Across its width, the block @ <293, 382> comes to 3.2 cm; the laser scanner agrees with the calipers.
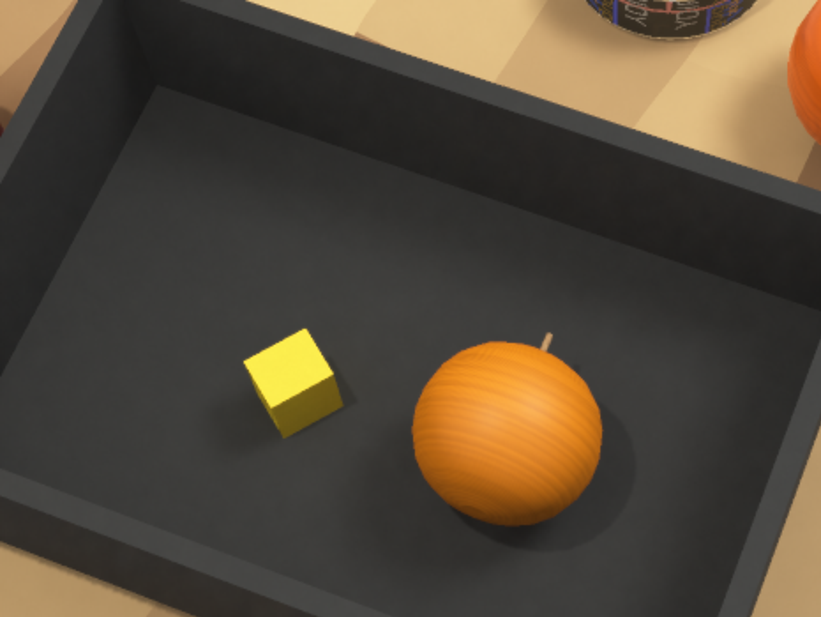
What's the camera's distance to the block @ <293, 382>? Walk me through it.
Actual size = 3.2 cm (given)
Edge pixels: (261, 401), (326, 365)
Size in pixels = √((326 - 261)² + (401 - 365)²) = 74 px
Focal length ≈ 1890 px
Depth = focal length · actual size / size in pixels = 1890 · 3.2 / 74 = 81.7 cm
